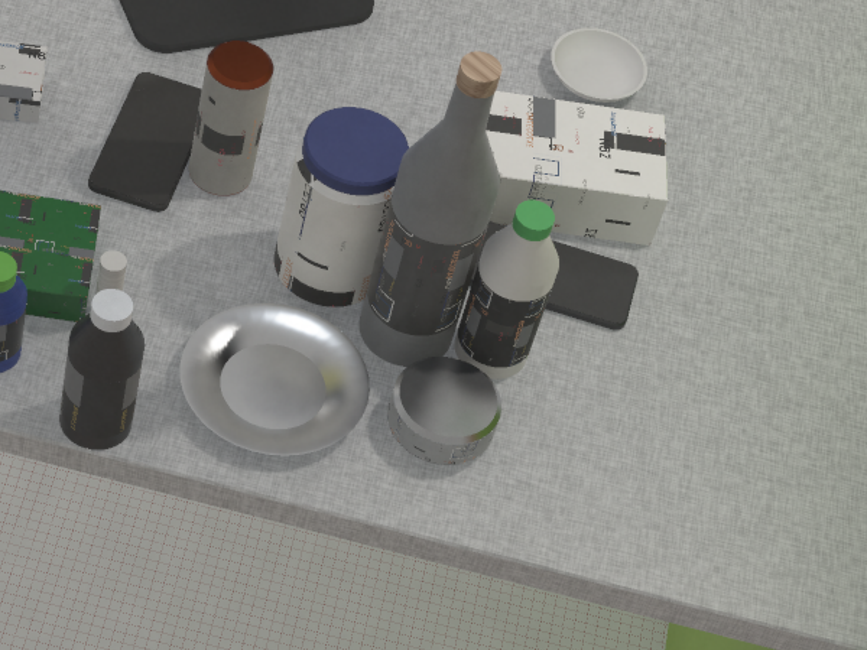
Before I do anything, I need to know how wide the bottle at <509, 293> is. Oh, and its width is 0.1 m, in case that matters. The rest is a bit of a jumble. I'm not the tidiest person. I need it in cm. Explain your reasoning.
True size = 10.0 cm (given)
No estimate is needed, so the answer is 10.0 cm.
